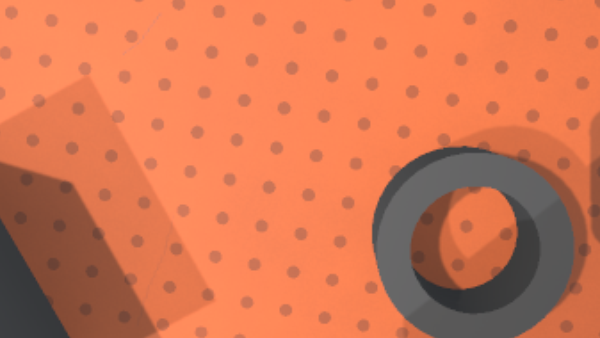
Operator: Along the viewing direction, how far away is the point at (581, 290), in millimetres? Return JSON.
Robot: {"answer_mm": 164}
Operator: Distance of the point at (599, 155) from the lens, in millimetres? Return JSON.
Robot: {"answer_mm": 159}
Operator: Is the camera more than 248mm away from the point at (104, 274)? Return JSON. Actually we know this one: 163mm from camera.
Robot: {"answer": false}
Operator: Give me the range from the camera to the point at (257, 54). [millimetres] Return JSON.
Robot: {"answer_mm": 153}
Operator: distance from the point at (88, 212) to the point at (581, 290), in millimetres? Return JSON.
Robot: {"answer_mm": 133}
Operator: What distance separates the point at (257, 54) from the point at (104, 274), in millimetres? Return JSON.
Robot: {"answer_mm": 72}
